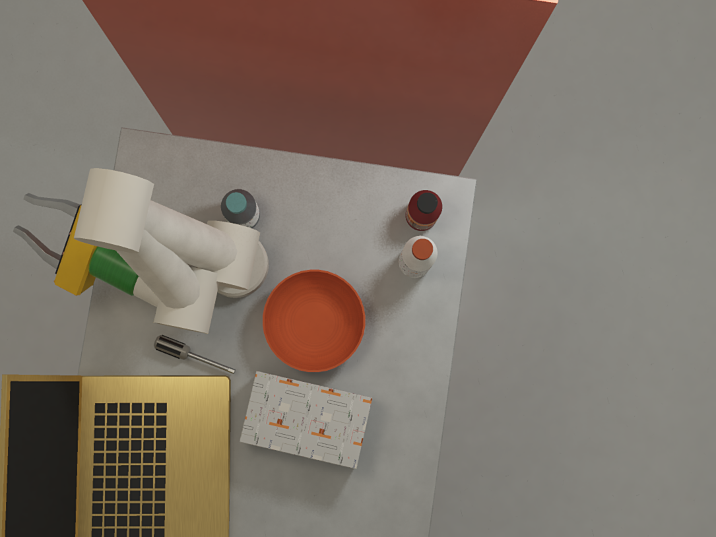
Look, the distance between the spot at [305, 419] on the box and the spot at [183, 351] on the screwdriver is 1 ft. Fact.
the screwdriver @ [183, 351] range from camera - 6.9 ft
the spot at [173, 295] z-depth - 6.1 ft
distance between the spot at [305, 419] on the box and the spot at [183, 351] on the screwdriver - 1 ft
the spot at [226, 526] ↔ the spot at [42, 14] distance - 7.3 ft
